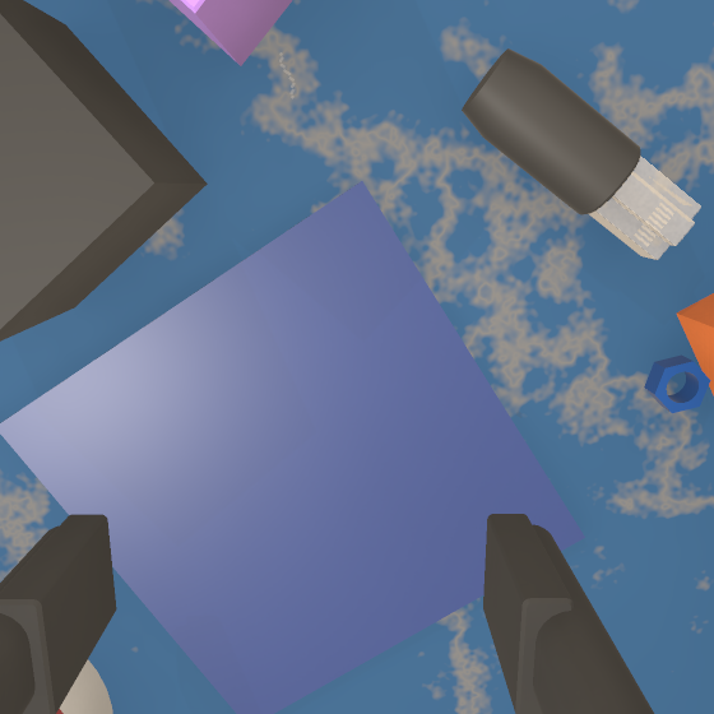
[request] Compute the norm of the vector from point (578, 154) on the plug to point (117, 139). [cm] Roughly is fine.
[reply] 7
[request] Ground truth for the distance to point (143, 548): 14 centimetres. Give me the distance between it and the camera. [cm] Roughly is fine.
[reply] 14
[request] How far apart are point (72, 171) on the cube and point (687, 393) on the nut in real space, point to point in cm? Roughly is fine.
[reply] 12
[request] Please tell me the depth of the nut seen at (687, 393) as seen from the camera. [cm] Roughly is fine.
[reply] 13
